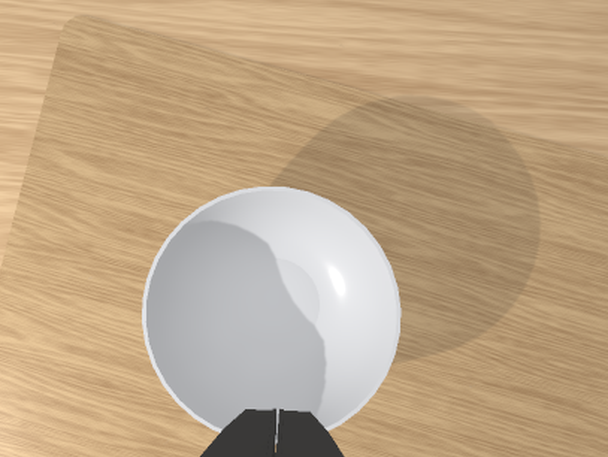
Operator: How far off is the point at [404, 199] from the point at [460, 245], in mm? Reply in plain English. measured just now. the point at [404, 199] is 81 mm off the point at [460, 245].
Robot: Taking depth into account, the point at [460, 245] and the point at [404, 199] are 81 mm apart.
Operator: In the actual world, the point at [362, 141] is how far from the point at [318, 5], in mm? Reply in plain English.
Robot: The straight-line distance between the point at [362, 141] and the point at [318, 5] is 157 mm.
